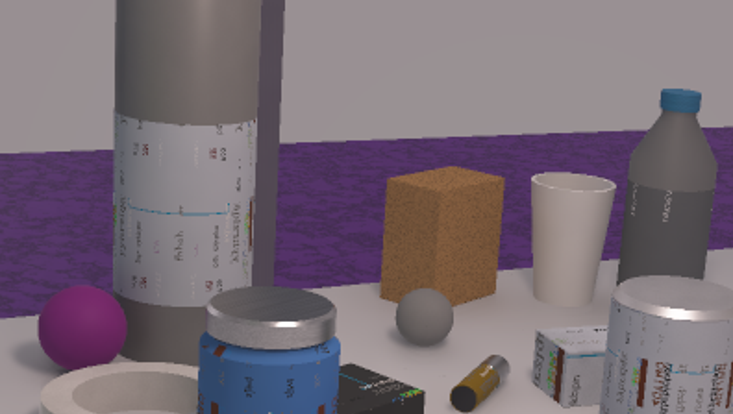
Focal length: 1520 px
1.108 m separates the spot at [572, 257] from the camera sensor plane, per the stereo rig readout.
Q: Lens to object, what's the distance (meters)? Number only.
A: 1.108
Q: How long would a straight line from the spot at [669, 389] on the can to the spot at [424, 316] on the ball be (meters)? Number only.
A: 0.261
